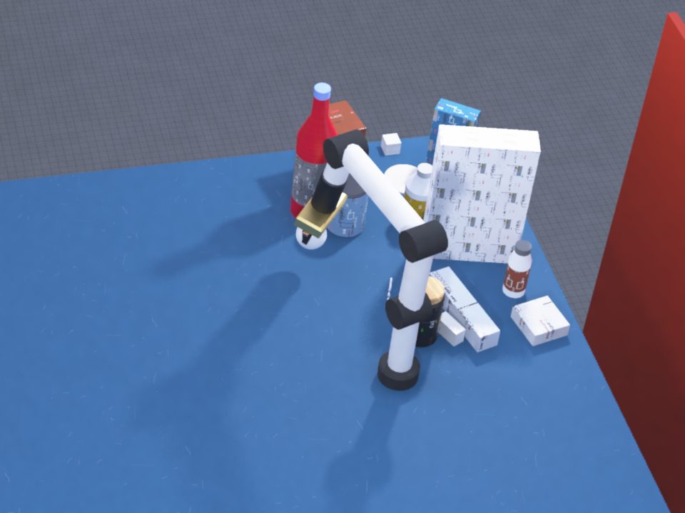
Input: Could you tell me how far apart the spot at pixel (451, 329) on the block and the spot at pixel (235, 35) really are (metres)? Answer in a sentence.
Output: The 3D distance between the spot at pixel (451, 329) on the block and the spot at pixel (235, 35) comes to 2.27m.
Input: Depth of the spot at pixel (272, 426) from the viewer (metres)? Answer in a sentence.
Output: The range from the camera to the spot at pixel (272, 426) is 3.06m.
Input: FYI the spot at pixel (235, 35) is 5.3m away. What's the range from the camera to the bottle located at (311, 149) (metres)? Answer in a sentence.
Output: Relative to the camera, the bottle located at (311, 149) sits at a depth of 3.32m.
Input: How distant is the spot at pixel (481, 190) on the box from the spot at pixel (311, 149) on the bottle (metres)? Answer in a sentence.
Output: A straight line from the spot at pixel (311, 149) on the bottle to the spot at pixel (481, 190) on the box would be 0.32m long.
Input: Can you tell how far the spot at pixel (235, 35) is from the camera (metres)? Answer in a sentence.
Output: The camera is separated from the spot at pixel (235, 35) by 5.3m.
